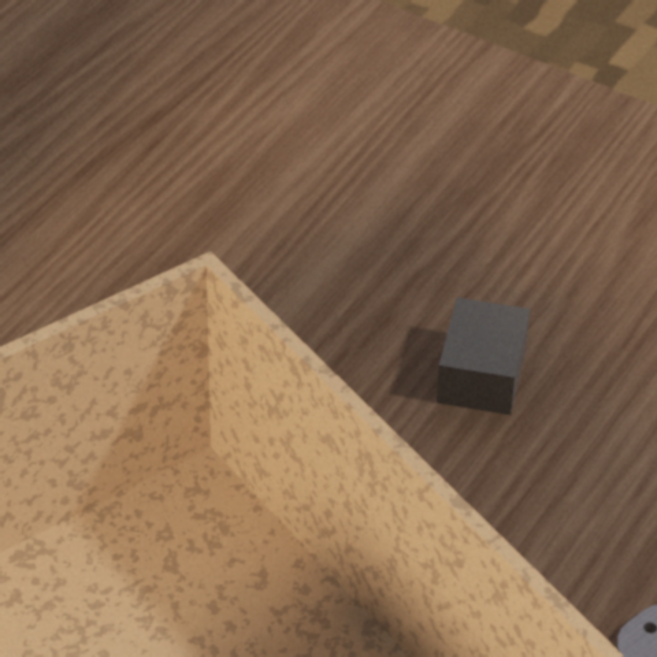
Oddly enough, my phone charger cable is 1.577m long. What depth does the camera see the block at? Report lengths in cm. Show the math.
Physical size ≈ 3.5 cm
Edges: (474, 409), (491, 302)
Size in pixels = √((491 − 474)² + (409 − 302)²) = 108 px
Focal length ≈ 2400 px
Depth = focal length × physical size ÷ size in pixels = 2400 × 3.5 ÷ 108 = 77.8 cm
